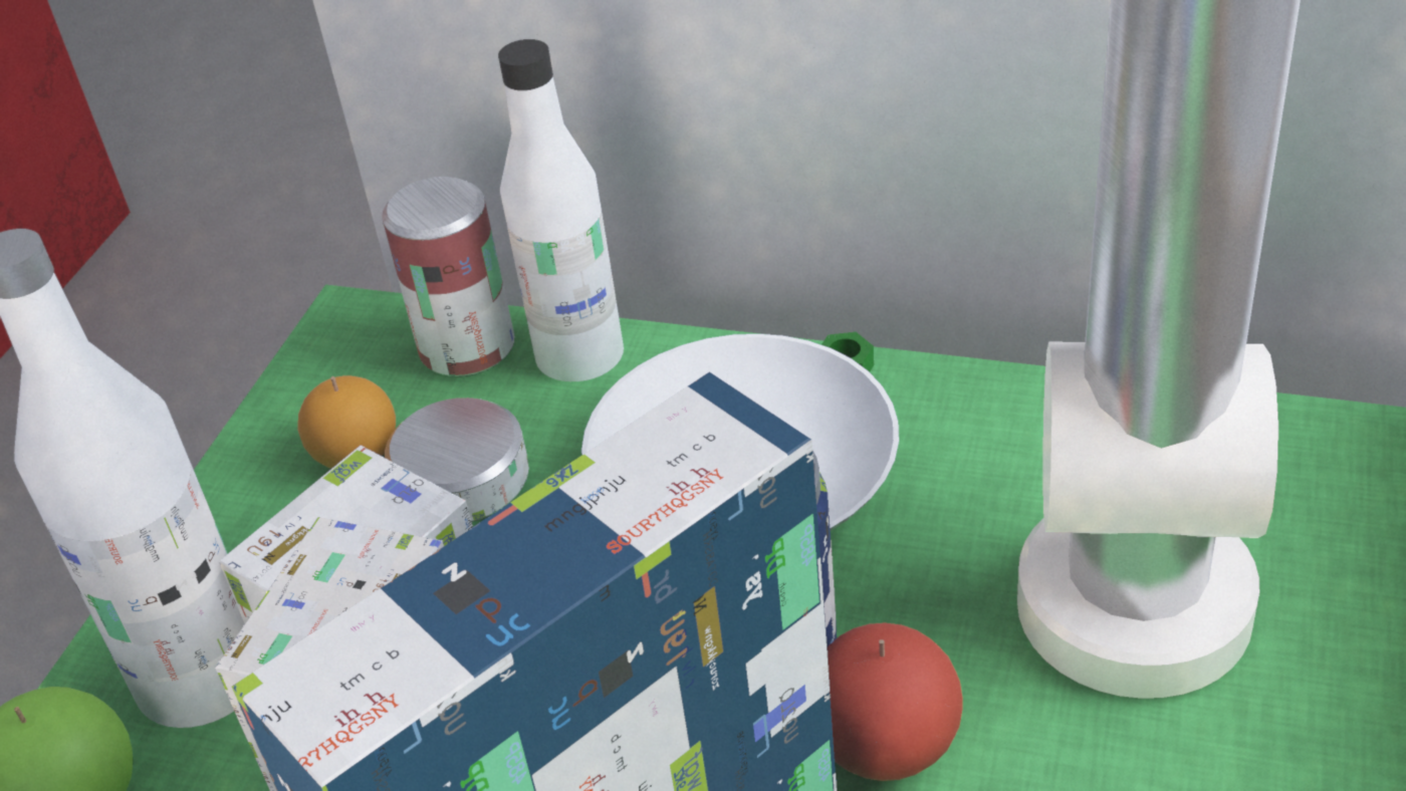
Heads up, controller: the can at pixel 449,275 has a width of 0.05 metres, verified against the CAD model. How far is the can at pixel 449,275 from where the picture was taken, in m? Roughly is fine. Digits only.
0.83
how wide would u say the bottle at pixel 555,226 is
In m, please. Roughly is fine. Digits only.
0.05
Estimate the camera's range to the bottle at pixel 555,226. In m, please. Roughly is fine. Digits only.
0.8
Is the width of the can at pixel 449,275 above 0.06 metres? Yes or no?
no
